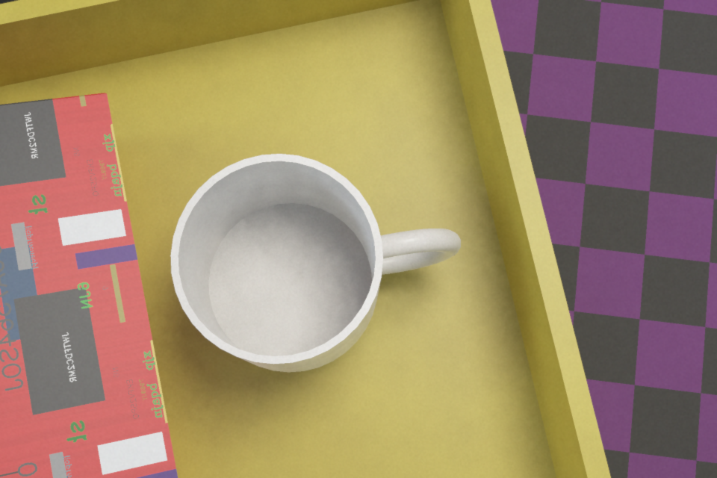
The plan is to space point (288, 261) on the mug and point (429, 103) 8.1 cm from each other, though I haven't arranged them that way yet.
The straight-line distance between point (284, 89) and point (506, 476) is 22 cm.
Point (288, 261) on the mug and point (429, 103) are 10.8 cm apart.
